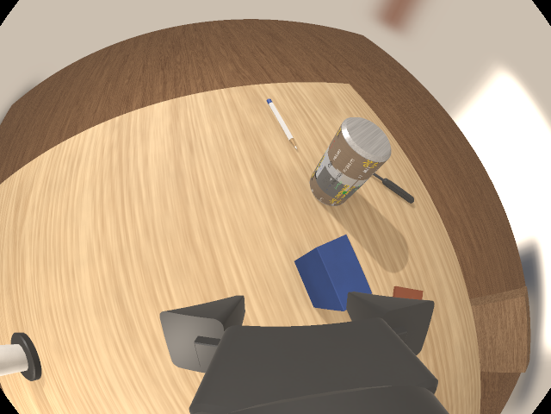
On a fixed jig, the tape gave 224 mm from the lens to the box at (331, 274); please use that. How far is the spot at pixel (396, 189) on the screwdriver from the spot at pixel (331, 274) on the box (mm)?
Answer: I get 314 mm.
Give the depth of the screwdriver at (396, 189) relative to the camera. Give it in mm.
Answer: It's 419 mm away.
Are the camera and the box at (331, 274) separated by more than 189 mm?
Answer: yes
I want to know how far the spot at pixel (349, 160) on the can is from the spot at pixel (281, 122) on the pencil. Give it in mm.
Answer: I get 233 mm.
